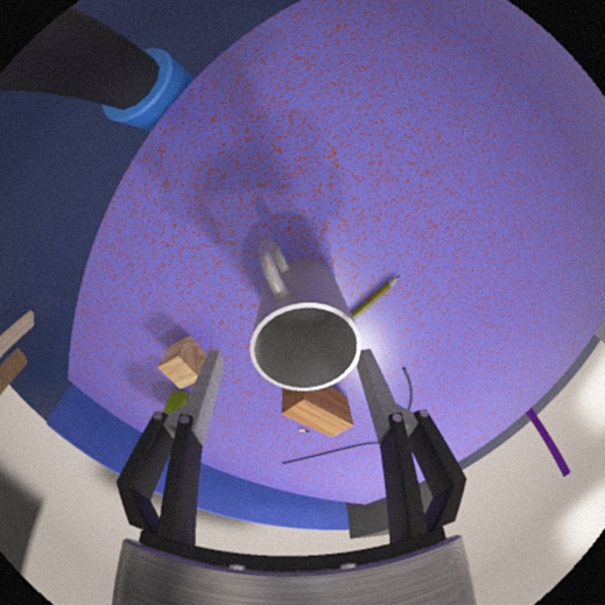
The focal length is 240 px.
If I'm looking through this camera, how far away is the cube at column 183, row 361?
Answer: I'd estimate 24 cm.
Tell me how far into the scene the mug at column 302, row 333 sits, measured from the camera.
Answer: About 25.6 cm.
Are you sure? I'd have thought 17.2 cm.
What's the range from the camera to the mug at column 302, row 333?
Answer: It's 25.6 cm away.
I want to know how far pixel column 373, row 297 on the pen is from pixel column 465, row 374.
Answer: approx 27.2 cm
